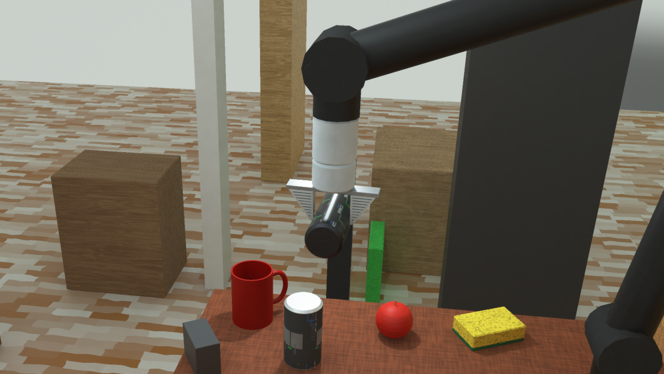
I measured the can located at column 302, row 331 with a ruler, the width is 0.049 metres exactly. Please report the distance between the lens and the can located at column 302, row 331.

0.891 metres

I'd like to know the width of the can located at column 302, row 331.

0.049 metres

